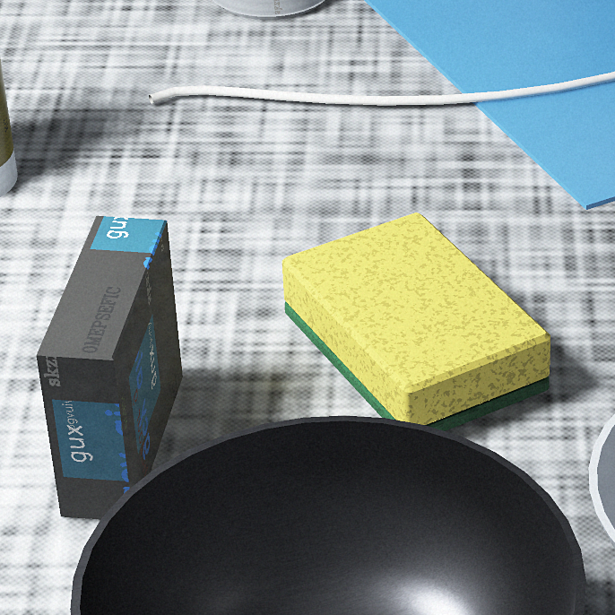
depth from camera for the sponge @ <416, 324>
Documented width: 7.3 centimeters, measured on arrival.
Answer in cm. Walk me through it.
True size ≈ 7.3 cm (from the question)
Opposite edges: (353, 386), (475, 264)
Size in the image = √((475 - 353)² + (386 - 264)²) = 173 px
Focal length ≈ 2150 px
Distance from the camera = focal length × true size / size in the image = 2150 × 7.3 / 173 = 90.7 cm
